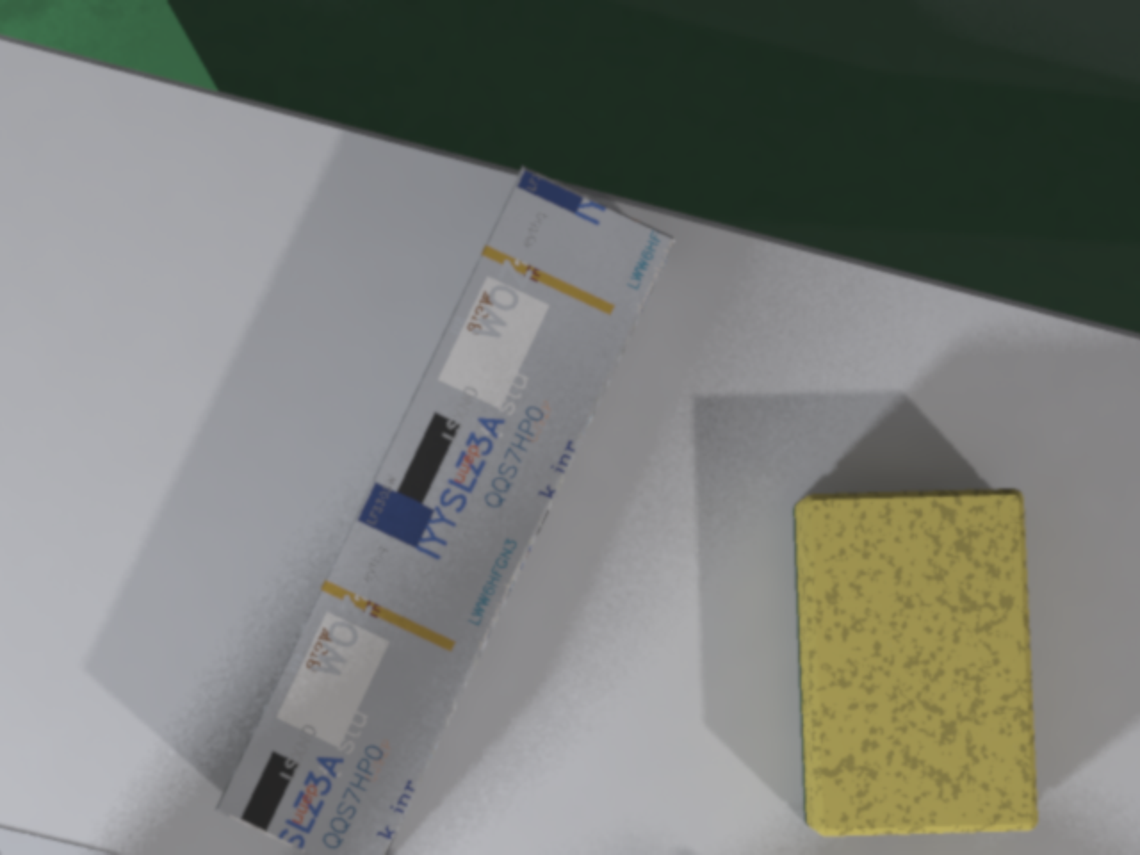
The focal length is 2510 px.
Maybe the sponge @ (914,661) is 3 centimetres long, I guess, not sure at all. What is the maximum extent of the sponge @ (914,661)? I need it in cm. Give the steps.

Distance ≈ 67.9 cm
Endpoints: (909, 492), (921, 832)
Size in the image = √((921 − 909)² + (832 − 492)²) = 340 px
True size = distance × size in the image ÷ focal length = 67.9 × 340 ÷ 2510 = 9.2 cm
